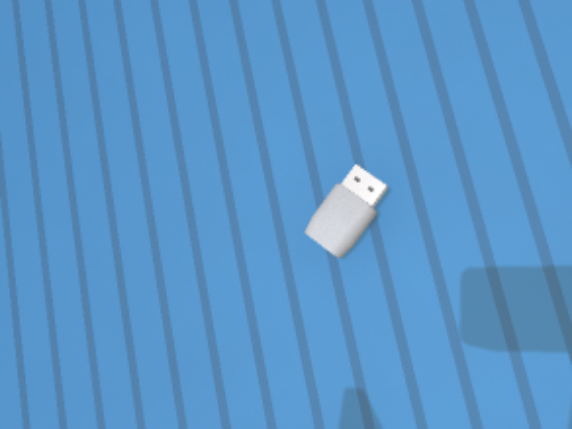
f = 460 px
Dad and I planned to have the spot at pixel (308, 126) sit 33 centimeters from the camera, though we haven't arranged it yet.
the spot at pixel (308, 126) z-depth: 18 centimeters.
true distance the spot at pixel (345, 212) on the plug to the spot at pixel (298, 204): 2 centimeters.
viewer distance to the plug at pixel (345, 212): 16 centimeters.
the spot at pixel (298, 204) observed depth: 18 centimeters.
